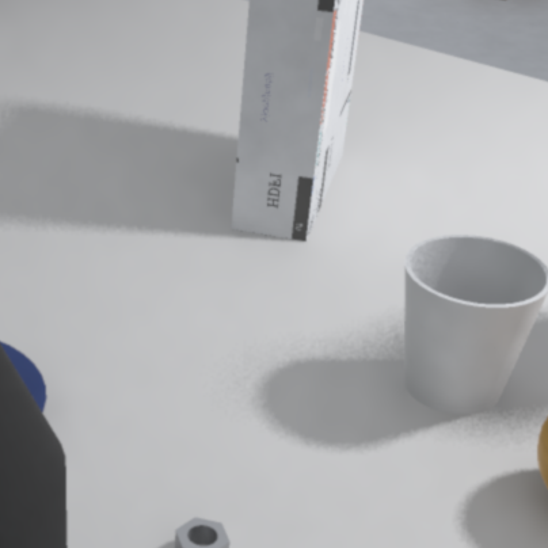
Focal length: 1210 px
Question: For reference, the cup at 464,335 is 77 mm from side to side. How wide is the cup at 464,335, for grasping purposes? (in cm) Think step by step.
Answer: Actual span = 7.7 cm (given)
No estimate is needed, so the answer is 7.7 cm.
